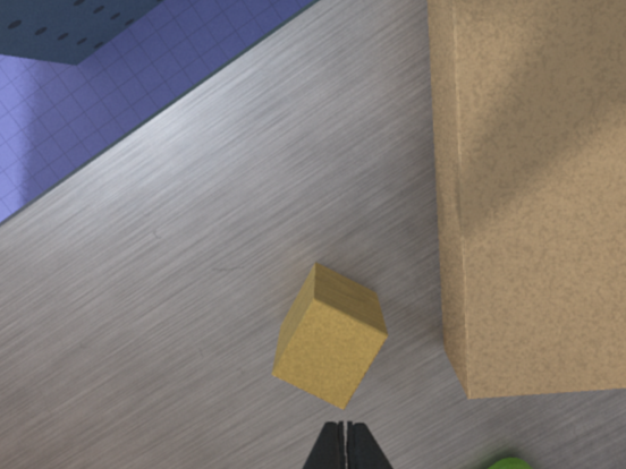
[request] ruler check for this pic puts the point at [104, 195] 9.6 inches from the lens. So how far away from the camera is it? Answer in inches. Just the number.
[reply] 9.6
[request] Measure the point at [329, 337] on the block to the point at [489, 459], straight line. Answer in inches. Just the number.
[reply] 4.7
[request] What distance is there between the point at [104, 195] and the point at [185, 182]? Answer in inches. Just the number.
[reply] 1.4
